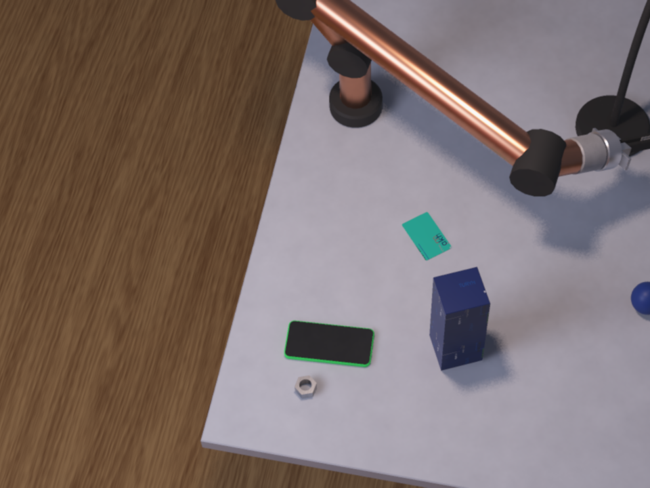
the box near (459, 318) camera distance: 2.23 meters
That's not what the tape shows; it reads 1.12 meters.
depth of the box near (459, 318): 1.12 meters
